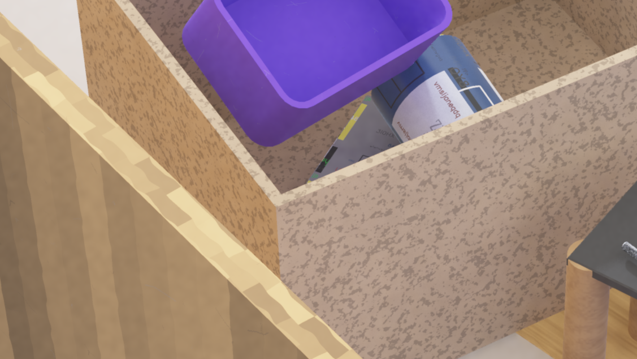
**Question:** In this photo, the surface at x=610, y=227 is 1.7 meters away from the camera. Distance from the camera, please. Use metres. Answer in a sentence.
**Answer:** It's 1.7 meters away.

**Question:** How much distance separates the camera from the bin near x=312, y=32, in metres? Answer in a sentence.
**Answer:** The camera is 1.8 meters from the bin near x=312, y=32.

